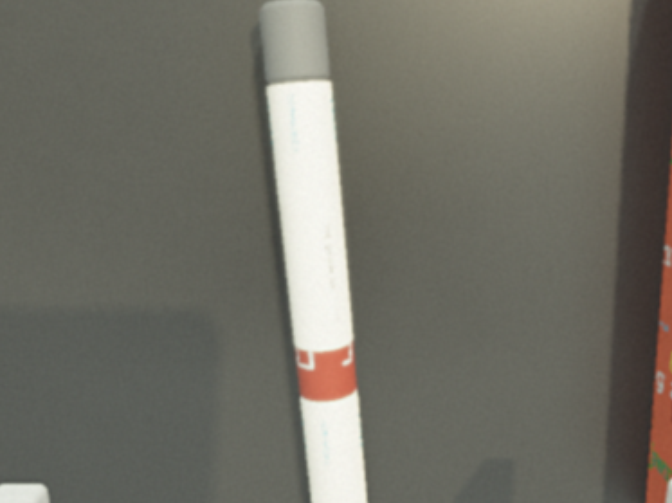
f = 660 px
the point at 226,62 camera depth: 0.11 m.
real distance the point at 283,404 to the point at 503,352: 0.04 m.
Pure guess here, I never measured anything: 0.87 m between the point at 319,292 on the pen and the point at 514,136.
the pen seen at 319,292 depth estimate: 0.11 m.
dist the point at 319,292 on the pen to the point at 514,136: 0.04 m.
